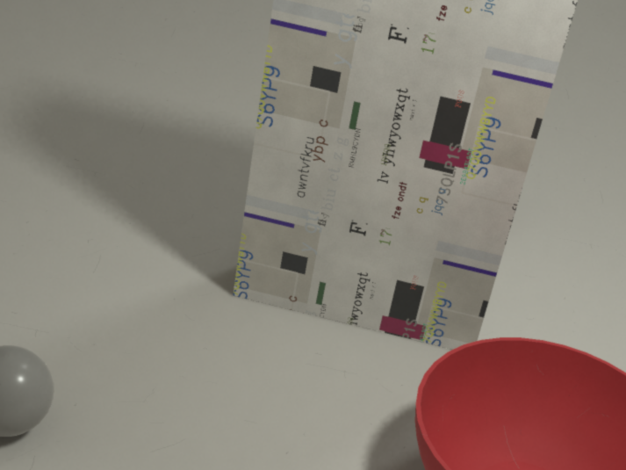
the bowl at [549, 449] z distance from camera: 77.9 centimetres
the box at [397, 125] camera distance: 77.9 centimetres
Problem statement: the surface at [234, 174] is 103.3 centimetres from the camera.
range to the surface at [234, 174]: 103.3 centimetres
